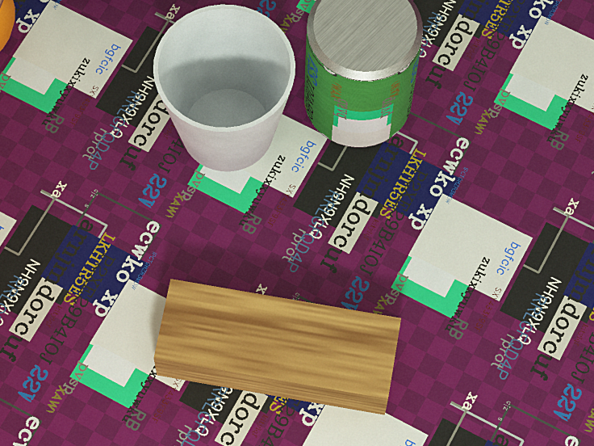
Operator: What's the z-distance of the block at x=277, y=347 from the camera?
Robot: It's about 116.6 cm away.
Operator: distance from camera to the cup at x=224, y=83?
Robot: Around 126.4 cm.
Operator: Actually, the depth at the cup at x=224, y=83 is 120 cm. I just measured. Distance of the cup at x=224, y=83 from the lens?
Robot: The depth is 120 cm.
